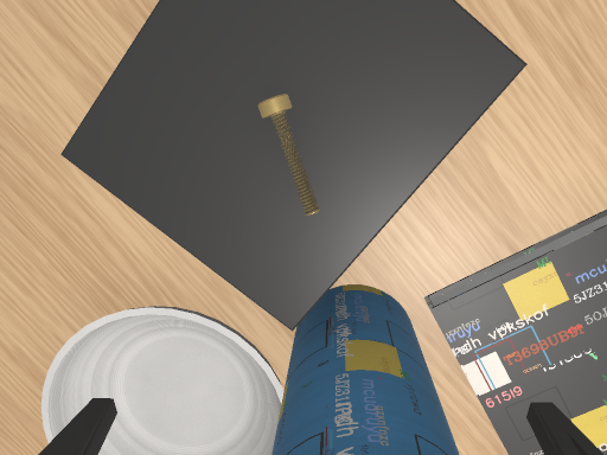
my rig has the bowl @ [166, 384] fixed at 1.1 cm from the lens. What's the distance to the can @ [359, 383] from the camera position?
~12.6 cm.

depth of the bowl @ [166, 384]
1.1 cm can't be right. It looks like about 21.9 cm.

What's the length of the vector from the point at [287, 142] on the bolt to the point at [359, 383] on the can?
~7.2 cm.

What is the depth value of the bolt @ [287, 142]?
~13.7 cm.

